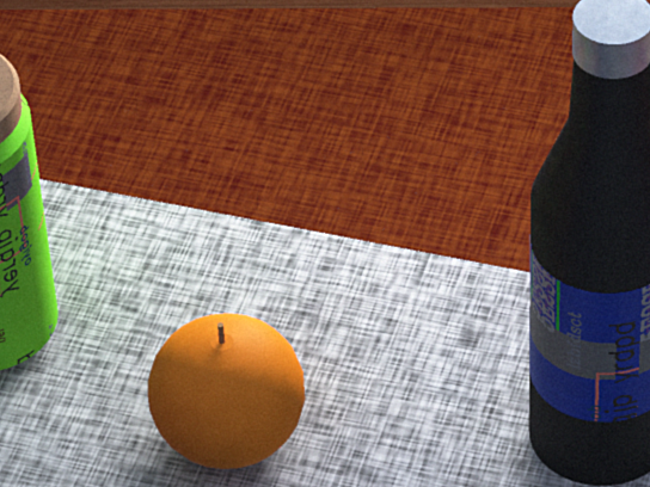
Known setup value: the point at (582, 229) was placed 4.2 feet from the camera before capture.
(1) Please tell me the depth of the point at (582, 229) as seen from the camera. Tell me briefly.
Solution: Depth: 4.2 feet.
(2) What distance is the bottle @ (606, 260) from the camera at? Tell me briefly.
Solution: 4.2 feet.
